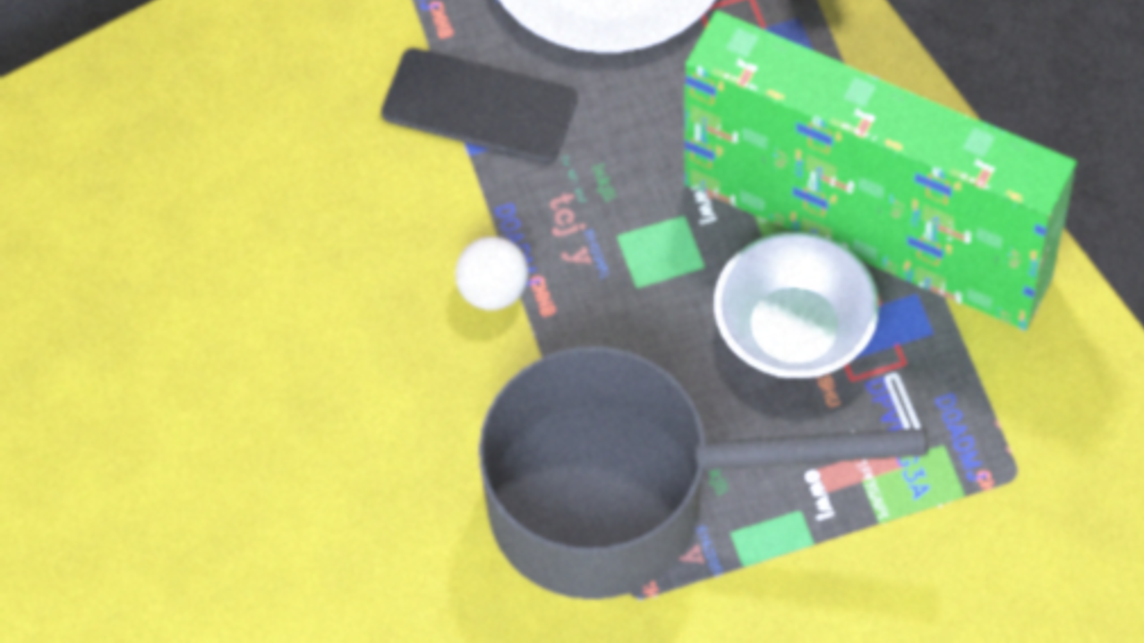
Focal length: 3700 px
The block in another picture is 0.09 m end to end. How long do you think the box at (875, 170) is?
approximately 0.31 m

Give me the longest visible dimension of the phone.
approximately 0.15 m

